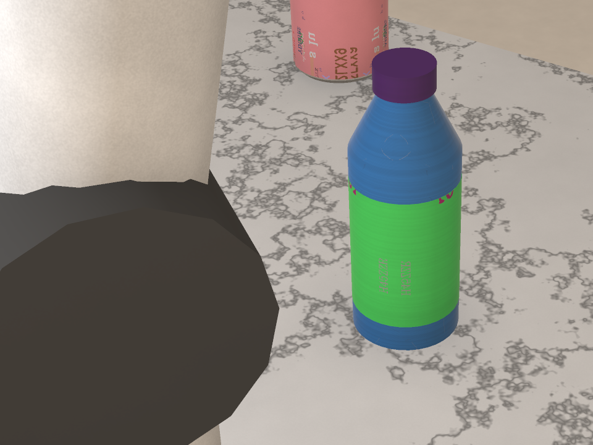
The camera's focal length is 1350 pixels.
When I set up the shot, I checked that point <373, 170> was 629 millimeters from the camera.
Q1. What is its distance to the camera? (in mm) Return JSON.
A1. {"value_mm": 629}

